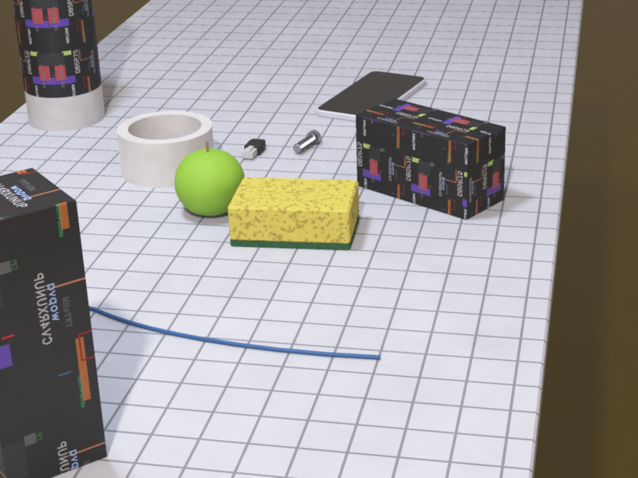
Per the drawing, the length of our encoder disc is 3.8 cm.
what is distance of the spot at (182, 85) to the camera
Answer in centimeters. Estimated at 163.6 cm.
